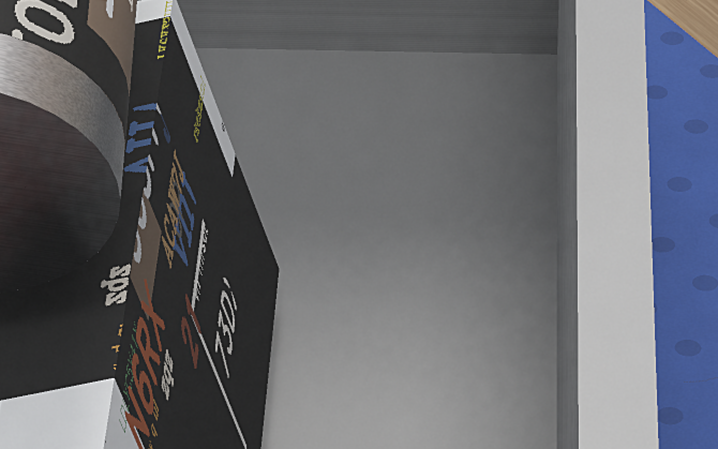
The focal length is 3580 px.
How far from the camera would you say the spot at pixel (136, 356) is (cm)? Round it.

77 centimetres

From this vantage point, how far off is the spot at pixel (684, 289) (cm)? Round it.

92 centimetres

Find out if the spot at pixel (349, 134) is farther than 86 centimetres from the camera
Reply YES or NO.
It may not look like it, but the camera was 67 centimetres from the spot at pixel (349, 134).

NO

